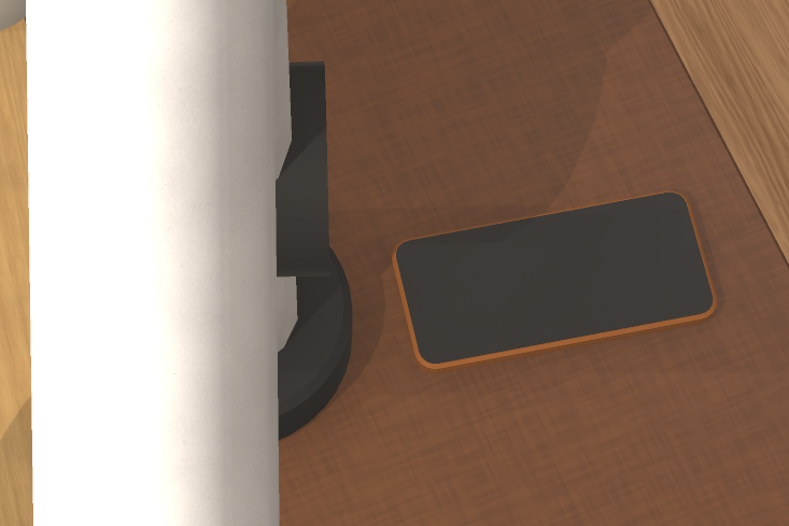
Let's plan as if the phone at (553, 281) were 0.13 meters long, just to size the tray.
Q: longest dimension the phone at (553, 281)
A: About 0.15 meters.
